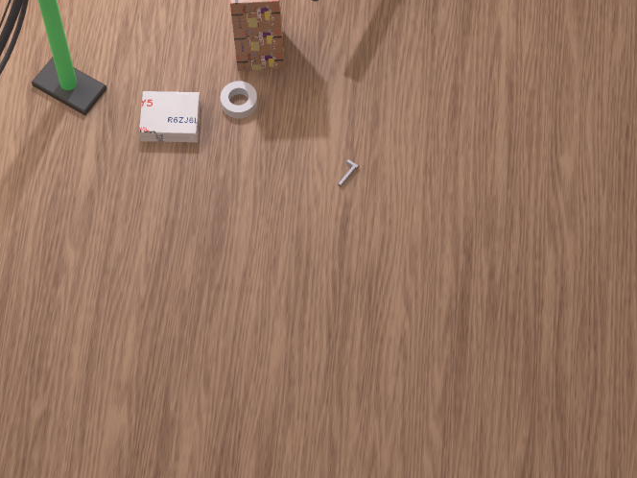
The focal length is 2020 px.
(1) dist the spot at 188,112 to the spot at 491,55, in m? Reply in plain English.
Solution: Somewhere around 0.49 m.
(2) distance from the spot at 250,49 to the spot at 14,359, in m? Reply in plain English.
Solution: 0.61 m or so.
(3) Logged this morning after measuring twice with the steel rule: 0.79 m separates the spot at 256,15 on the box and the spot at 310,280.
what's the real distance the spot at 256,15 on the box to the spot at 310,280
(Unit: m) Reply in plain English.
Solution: It's 0.79 m.
